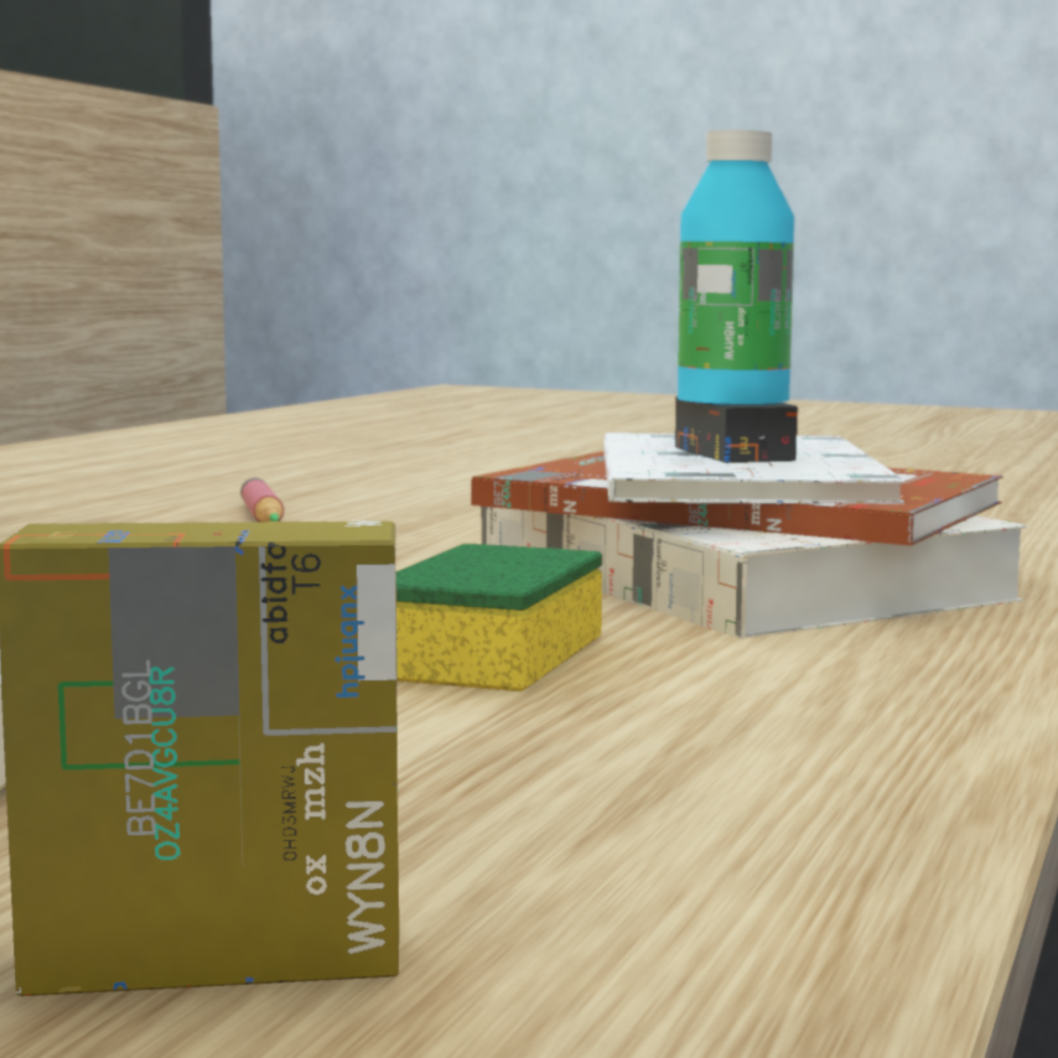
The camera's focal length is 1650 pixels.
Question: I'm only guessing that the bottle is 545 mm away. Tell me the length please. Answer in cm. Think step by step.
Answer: Depth ≈ 73.6 cm
Endpoints: (733, 403), (739, 131)
Apparent span = √((739 − 733)² + (403 − 131)²) = 272 px
Actual span = depth × apparent span / focal length = 73.6 × 272 / 1650 = 12.1 cm
